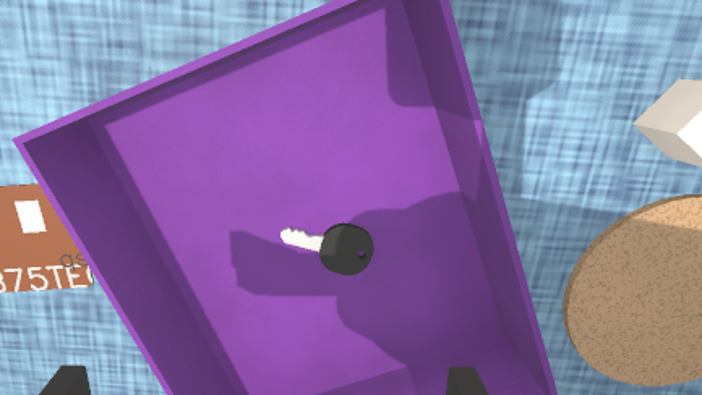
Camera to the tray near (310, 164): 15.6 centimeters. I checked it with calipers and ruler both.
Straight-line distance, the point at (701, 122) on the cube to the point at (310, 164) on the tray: 12.5 centimeters.
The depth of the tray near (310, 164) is 15.6 centimeters.
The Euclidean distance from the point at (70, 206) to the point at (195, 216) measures 4.7 centimeters.
